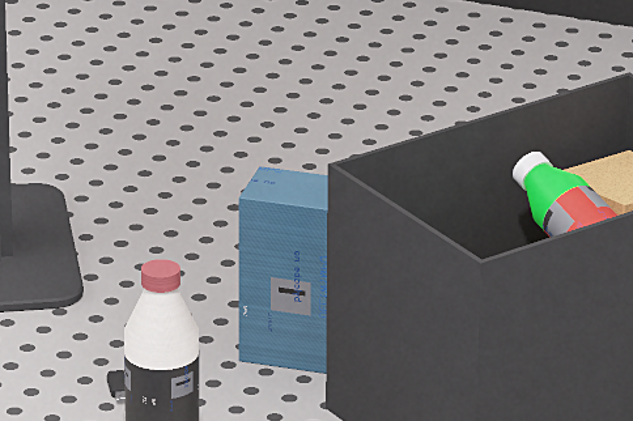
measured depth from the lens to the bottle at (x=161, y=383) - 10 ft
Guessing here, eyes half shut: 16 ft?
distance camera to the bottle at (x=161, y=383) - 10 ft
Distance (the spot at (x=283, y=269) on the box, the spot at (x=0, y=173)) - 1 ft
